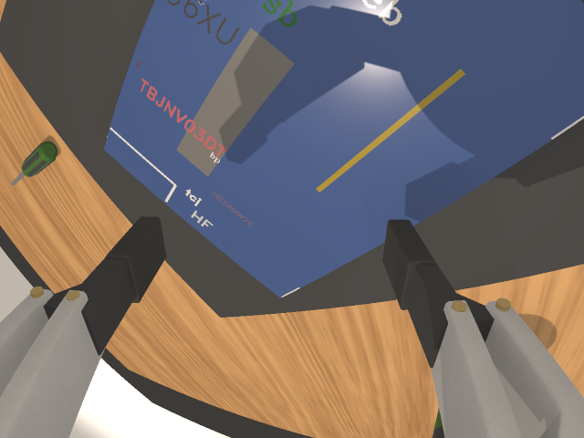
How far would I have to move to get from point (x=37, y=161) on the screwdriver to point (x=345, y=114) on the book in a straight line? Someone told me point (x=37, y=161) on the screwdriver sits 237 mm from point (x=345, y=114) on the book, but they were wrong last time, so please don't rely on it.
Approximately 272 mm.

